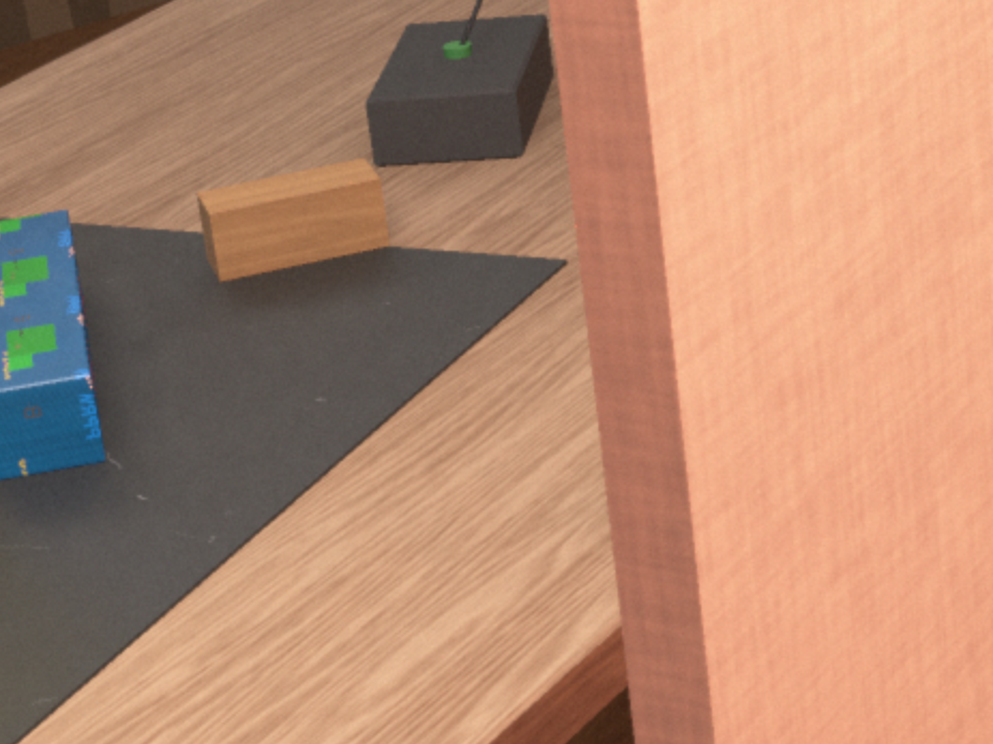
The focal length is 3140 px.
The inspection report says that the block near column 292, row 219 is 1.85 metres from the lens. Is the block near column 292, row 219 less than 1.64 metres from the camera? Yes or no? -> no
